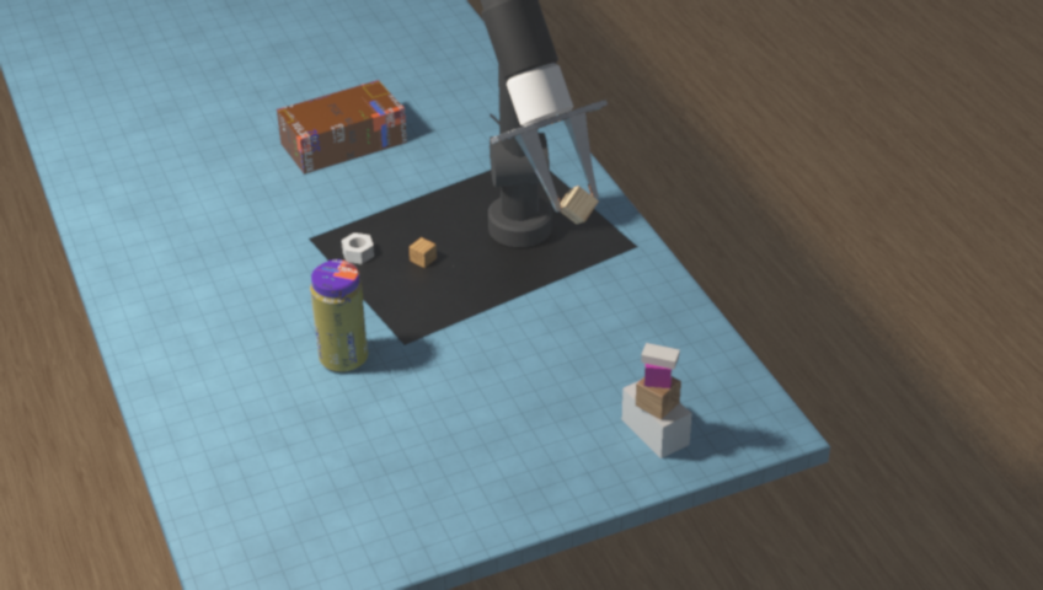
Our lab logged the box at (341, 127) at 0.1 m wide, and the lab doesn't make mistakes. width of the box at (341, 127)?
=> 0.1 m
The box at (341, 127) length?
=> 0.2 m
